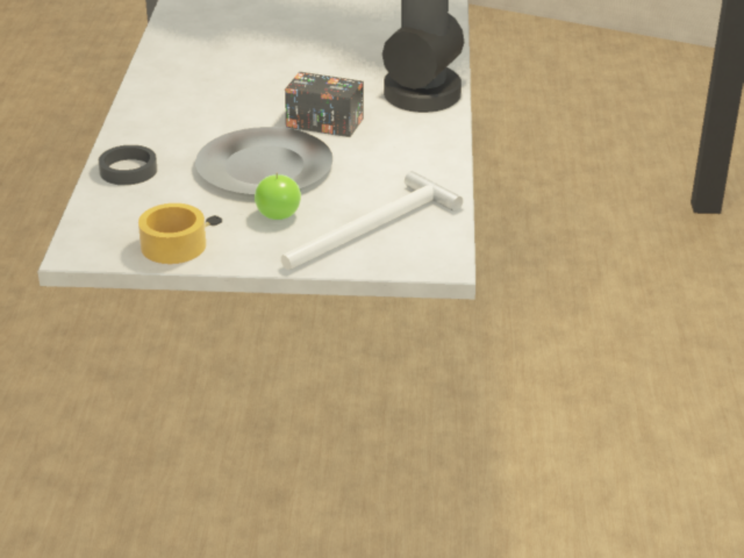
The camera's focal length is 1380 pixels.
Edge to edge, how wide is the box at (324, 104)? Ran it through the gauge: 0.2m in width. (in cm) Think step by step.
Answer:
Physical span ~ 20.0 cm, as given
No estimate is needed, so the answer is 20.0 cm.
